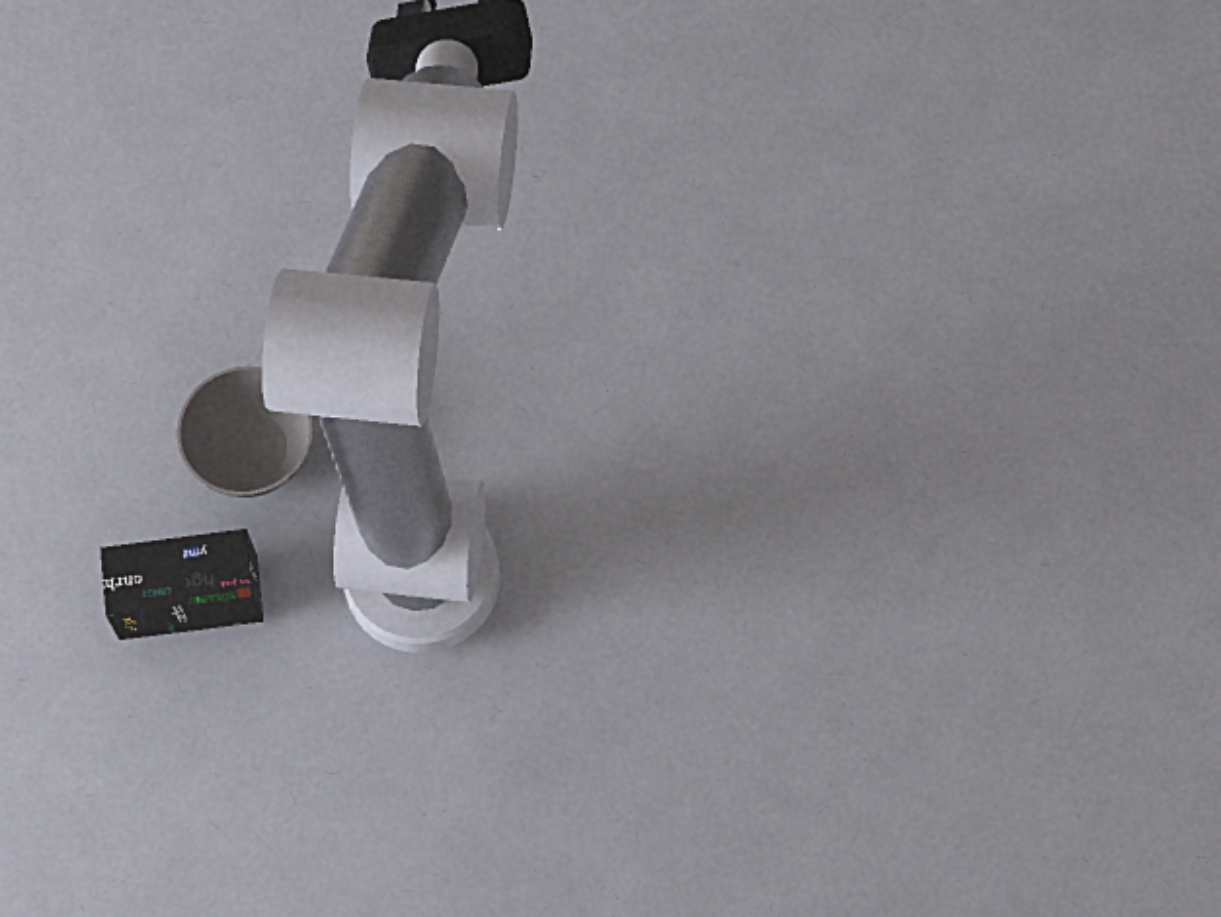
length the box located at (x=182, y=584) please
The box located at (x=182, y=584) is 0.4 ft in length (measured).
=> 0.4 ft.
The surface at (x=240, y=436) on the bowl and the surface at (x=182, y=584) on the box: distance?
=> Approx. 0.5 ft.
